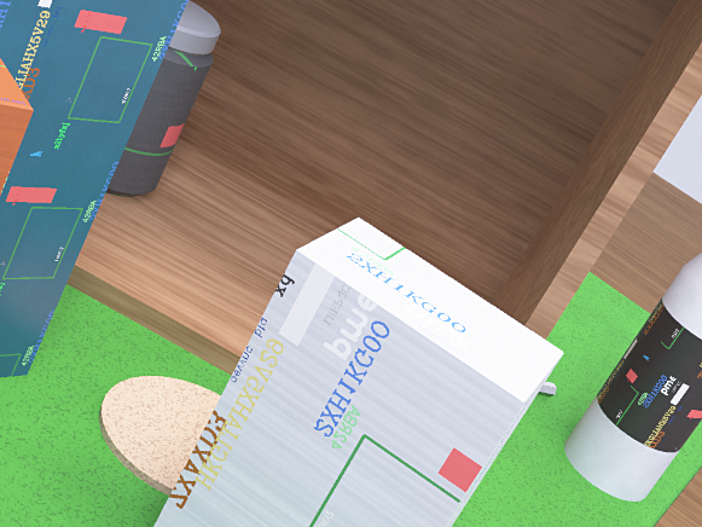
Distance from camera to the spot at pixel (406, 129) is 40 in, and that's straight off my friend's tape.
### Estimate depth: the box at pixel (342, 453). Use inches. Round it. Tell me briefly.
The depth is 23 in.

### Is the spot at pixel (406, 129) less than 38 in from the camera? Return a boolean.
False

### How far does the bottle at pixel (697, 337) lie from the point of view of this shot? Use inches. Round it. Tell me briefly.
The camera is 35 in from the bottle at pixel (697, 337).

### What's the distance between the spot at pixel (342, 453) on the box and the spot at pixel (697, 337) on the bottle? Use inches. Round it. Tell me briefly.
I get 15 in.

